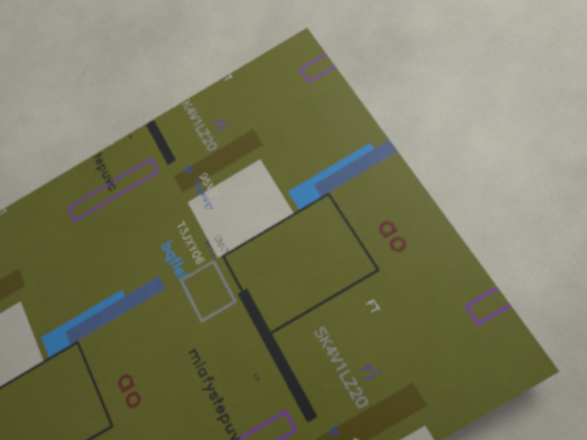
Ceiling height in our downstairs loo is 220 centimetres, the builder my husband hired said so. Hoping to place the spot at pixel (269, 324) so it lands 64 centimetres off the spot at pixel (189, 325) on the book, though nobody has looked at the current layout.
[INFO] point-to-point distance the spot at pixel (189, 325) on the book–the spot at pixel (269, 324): 3.2 centimetres.
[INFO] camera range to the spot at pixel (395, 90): 24.2 centimetres.
